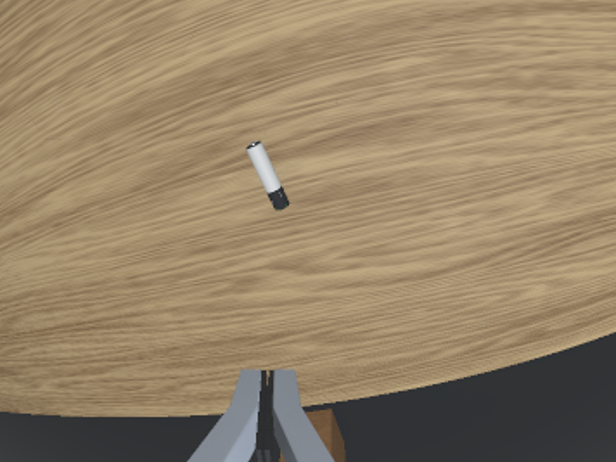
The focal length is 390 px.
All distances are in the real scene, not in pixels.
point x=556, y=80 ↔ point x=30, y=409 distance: 684mm
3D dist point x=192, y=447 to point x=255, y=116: 2386mm
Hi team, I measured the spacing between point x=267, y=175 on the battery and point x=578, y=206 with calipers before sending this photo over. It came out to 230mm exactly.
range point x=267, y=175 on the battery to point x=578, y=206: 230mm
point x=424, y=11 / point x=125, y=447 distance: 2831mm
